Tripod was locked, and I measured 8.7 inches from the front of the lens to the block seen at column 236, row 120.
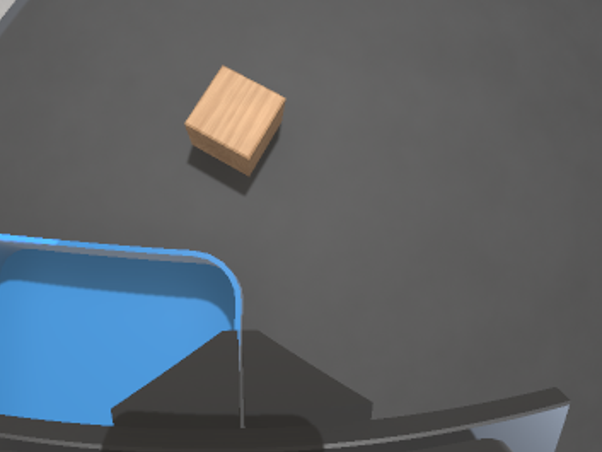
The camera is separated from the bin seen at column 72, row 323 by 9.1 inches.
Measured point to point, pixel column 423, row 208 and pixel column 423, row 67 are 3.3 inches apart.
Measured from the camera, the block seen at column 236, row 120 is 8.7 inches away.
